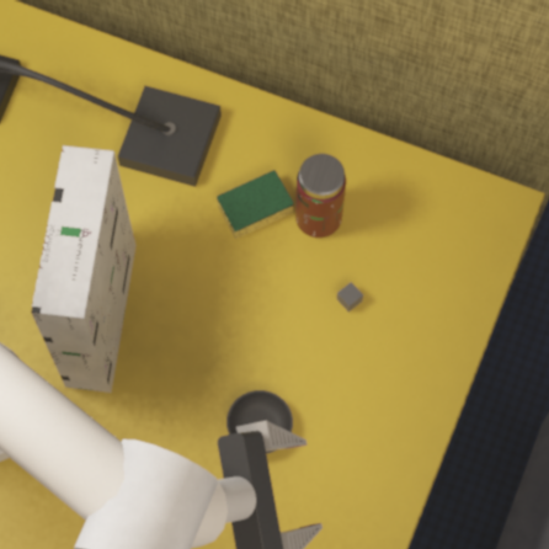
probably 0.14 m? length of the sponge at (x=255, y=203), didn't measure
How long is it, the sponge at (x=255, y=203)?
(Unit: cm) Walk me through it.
Depth ≈ 181.7 cm
Edges: (224, 218), (286, 189)
Span in the image = sqrt((286 - 224)^2 + (218 - 189)^2) = 68 px
Focal length ≈ 1390 px
Actual span = depth * span in the image / focal length = 181.7 * 68 / 1390 = 8.9 cm
